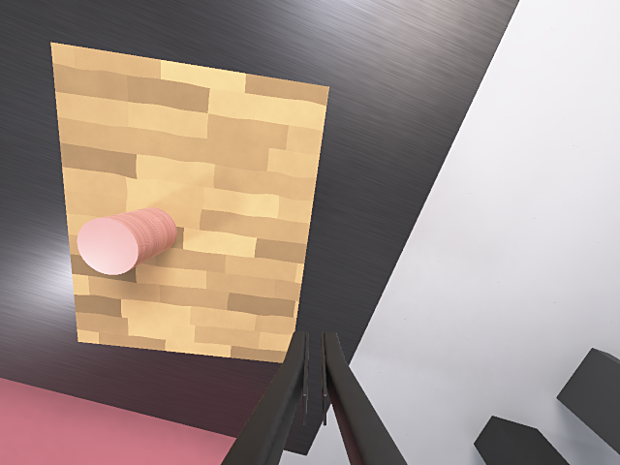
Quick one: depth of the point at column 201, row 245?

272 mm.

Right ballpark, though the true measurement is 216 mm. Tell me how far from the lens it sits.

It's 216 mm away.

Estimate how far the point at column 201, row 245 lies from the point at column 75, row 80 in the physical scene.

It comes to 153 mm.

